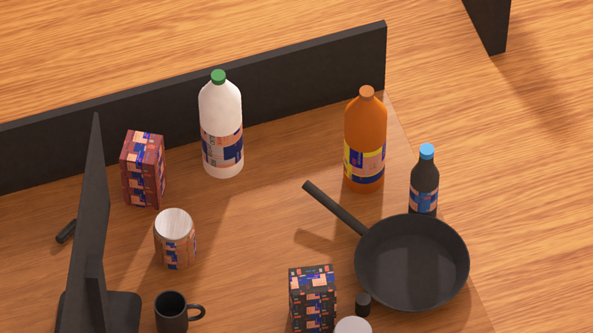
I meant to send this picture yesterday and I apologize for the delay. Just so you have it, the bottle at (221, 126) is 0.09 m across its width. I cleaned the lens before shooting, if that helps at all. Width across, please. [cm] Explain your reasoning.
True span ≈ 9.0 cm (from the question)
No estimate is needed, so the answer is 9.0 cm.
